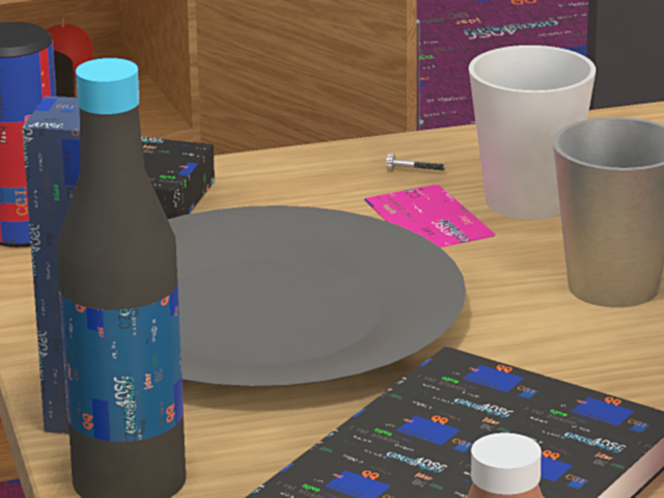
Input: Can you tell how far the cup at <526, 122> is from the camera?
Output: 1.57 meters.
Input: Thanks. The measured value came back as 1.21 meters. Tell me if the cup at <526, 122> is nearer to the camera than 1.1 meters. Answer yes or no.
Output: No.
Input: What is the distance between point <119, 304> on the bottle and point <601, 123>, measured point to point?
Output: 0.3 meters.
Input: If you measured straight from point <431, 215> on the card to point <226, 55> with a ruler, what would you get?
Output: 0.69 meters.
